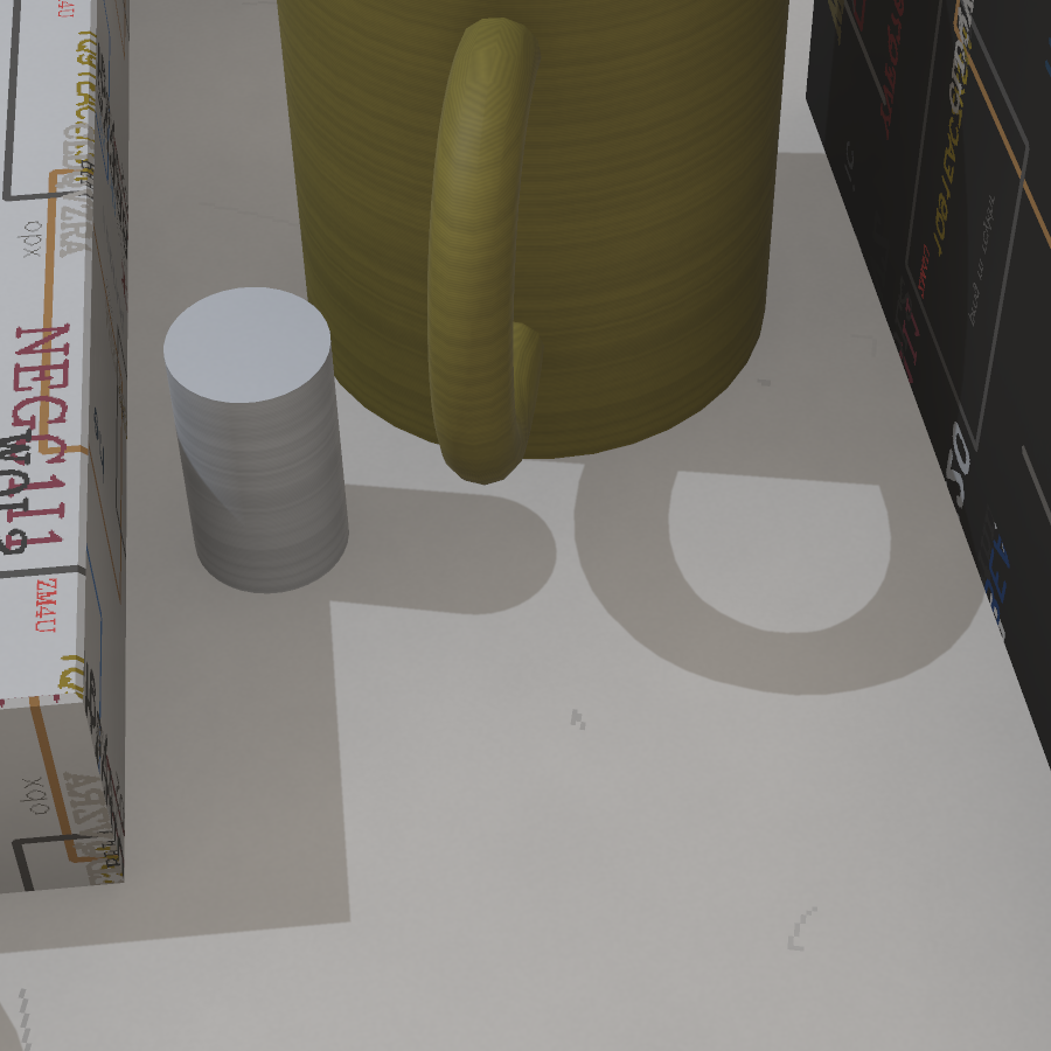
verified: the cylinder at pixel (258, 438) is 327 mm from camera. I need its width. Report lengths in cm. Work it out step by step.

Depth = 32.7 cm (as stated)
Endpoints: (179, 448), (339, 432)
Size in the image = sqrt((339 - 179)^2 + (448 - 432)^2) = 161 px
Focal length ≈ 2540 px
Physical size = depth * size in the image / focal length = 32.7 * 161 / 2540 = 2.1 cm
